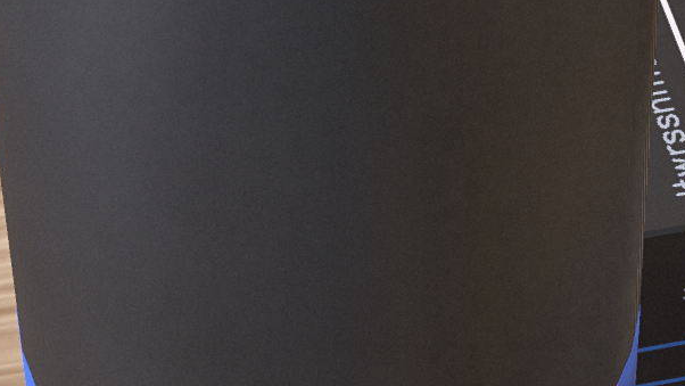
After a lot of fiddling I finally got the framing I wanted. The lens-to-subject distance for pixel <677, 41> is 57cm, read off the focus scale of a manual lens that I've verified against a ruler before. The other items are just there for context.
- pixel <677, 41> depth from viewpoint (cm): 57
